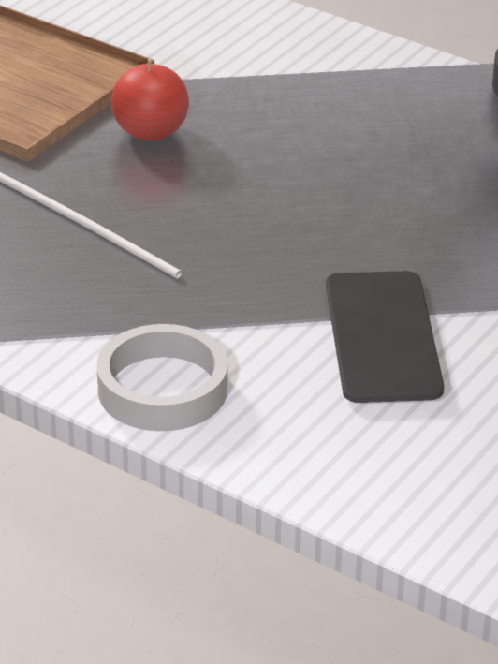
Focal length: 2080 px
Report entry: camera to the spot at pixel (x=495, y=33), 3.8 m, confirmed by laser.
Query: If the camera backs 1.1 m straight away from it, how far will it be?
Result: 4.9 m
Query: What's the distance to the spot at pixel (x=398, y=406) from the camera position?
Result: Approx. 1.48 m
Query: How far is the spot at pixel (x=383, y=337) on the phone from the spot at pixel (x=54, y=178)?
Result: Approx. 0.34 m
